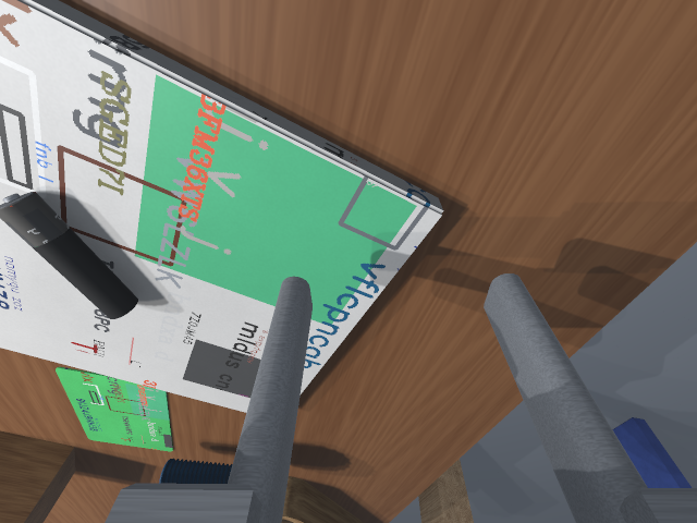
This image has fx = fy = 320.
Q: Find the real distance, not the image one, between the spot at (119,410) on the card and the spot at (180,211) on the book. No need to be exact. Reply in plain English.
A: Roughly 0.16 meters.
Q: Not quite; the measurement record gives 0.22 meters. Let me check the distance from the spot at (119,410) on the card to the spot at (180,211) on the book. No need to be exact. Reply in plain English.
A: Straight line: 0.22 meters.
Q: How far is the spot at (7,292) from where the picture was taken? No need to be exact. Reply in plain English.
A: 0.16 meters.
